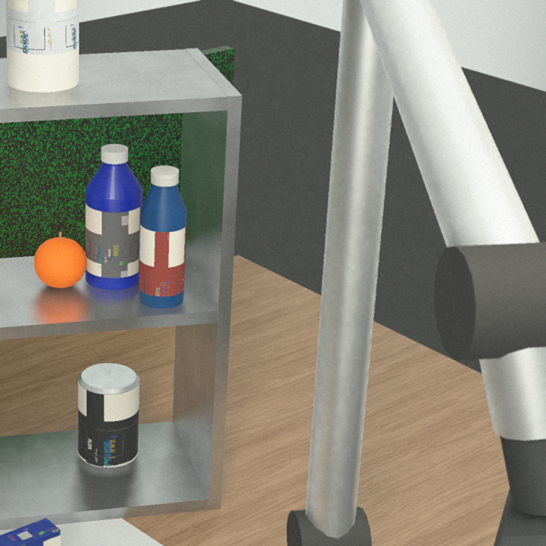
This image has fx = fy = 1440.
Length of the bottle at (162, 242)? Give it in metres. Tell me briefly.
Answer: About 0.16 m.
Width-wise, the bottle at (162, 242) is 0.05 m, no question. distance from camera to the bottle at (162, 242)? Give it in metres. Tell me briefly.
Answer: Depth: 1.61 m.
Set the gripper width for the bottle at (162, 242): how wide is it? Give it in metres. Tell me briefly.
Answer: 0.05 m wide.
